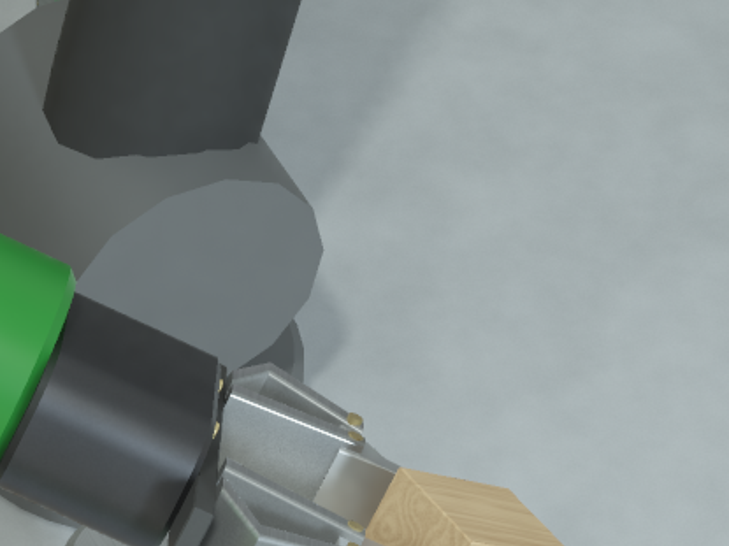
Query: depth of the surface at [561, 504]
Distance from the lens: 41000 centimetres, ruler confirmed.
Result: I think there's been a mix-up: it looks like 162.3 centimetres, not 41000 centimetres.
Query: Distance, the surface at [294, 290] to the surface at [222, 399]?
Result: 40.2 centimetres.
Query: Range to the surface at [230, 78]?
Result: 148.9 centimetres.
